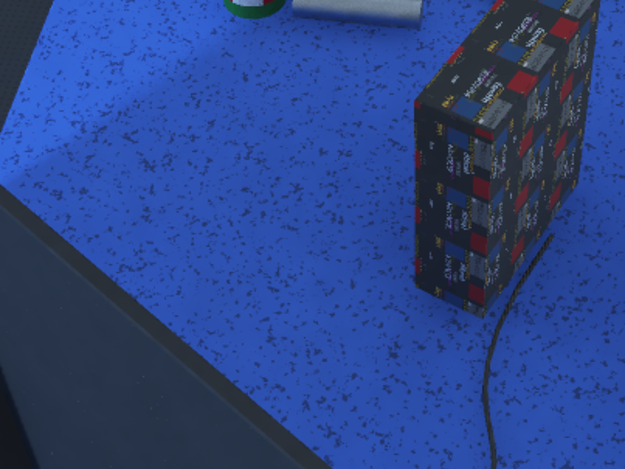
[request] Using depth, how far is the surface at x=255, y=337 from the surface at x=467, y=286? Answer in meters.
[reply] About 0.159 meters.
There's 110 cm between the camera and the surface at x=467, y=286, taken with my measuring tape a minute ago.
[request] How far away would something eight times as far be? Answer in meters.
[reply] 8.8 meters.
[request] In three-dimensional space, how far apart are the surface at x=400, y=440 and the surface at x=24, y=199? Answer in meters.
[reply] About 0.377 meters.
